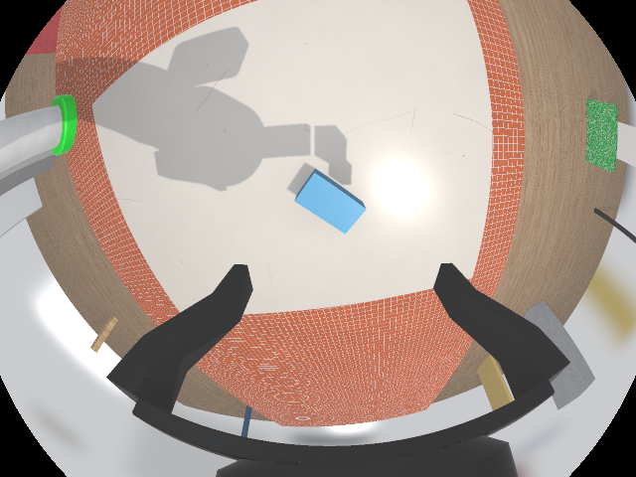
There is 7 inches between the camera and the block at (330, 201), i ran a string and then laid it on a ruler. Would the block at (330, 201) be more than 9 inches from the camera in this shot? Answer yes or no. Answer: no
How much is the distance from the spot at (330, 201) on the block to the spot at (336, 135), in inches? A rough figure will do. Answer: around 2 inches
